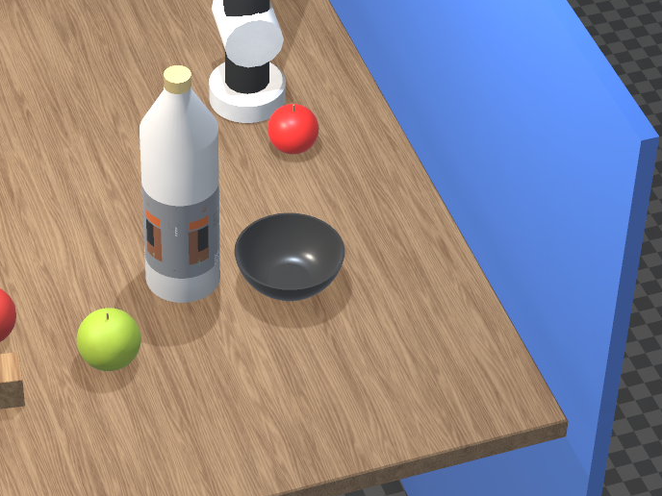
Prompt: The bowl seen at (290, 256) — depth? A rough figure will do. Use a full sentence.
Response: Relative to the camera, the bowl seen at (290, 256) sits at a depth of 2.8m.

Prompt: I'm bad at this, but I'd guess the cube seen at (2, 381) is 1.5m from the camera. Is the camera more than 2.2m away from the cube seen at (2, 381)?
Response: Yep.

